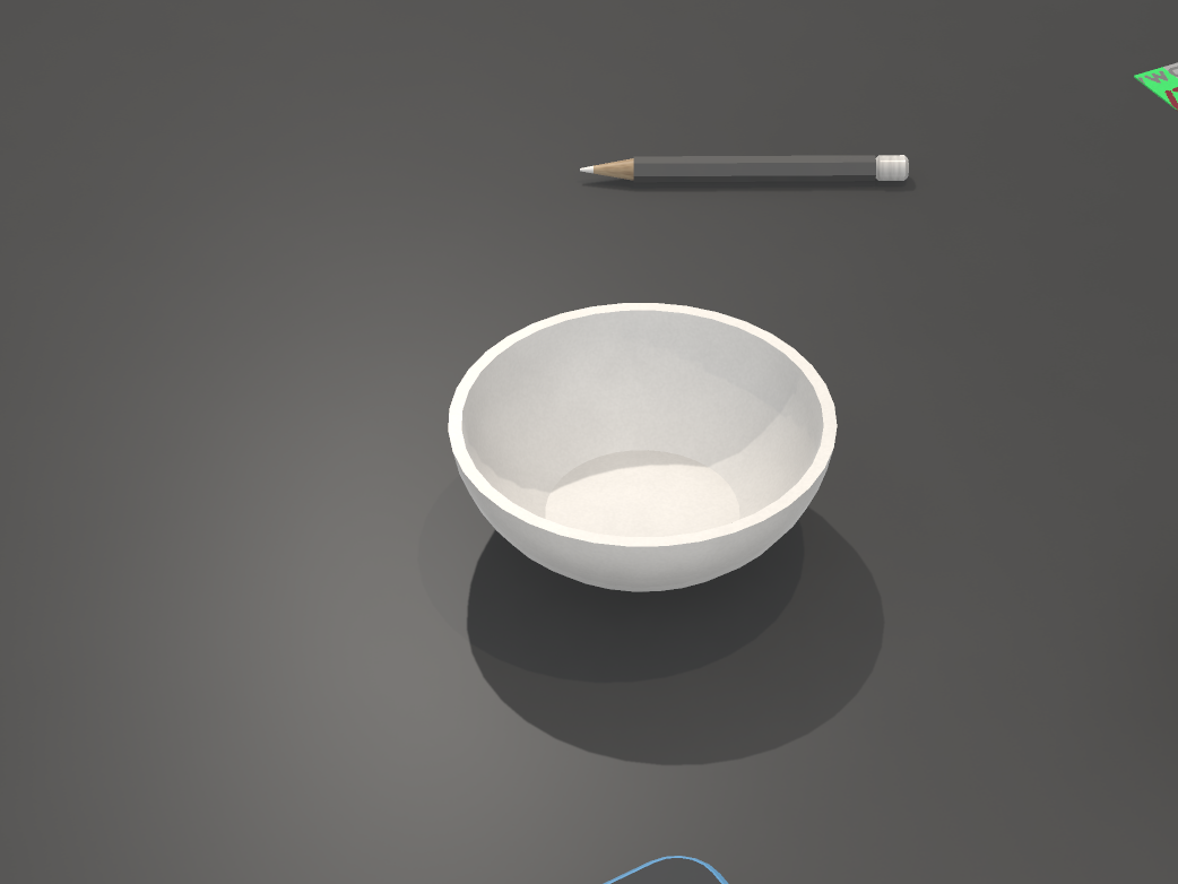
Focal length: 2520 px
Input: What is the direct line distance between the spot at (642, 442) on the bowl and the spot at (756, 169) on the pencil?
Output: 0.122 metres
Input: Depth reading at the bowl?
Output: 0.599 metres
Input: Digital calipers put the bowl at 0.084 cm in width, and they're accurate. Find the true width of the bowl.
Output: 0.084 cm can't be right. It looks like about 0.084 metres.
